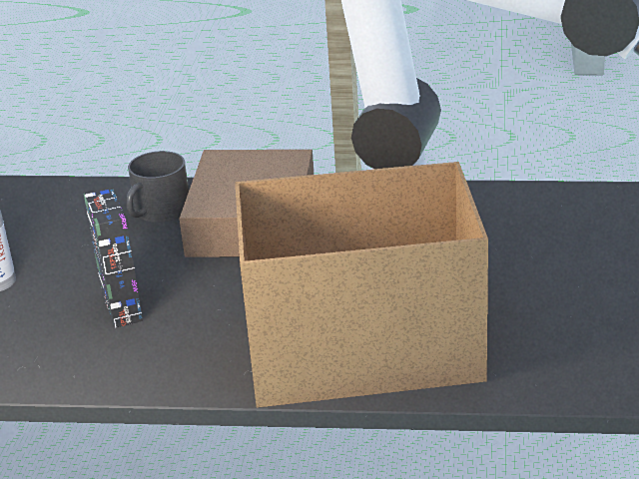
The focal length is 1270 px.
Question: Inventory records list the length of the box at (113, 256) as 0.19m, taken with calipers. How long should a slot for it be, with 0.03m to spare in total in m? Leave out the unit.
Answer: 0.22

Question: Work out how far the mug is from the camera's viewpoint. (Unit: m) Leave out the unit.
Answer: 1.97

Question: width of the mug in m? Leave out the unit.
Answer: 0.09

